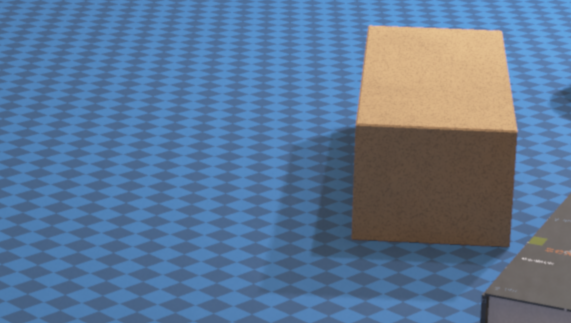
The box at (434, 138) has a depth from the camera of 0.764 m.
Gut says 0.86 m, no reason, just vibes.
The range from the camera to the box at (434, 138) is 0.764 m.
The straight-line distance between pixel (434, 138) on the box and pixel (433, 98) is 0.043 m.
